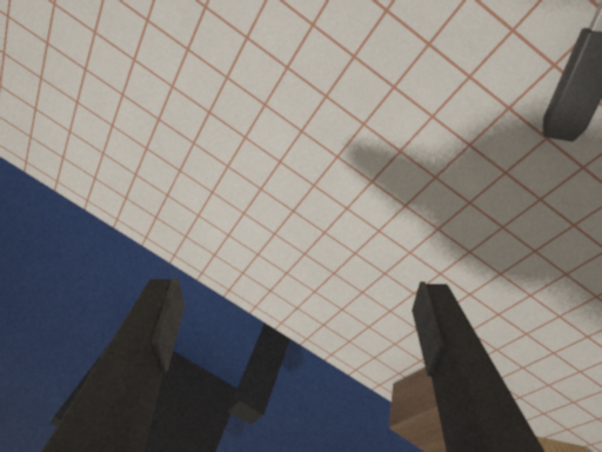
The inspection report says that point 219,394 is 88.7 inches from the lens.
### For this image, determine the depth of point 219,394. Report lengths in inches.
88.7

